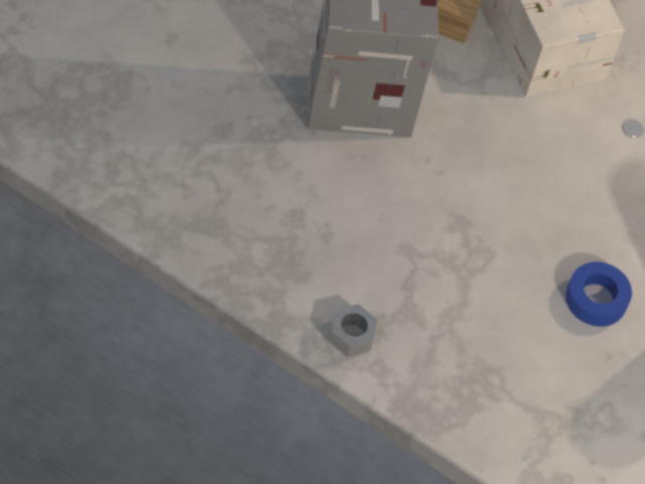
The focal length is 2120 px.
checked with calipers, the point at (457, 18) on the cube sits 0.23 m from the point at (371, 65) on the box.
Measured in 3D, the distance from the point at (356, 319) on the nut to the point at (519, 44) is 0.46 m.
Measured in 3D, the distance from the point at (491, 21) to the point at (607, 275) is 0.42 m.
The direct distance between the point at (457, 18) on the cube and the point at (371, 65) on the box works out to 0.23 m.
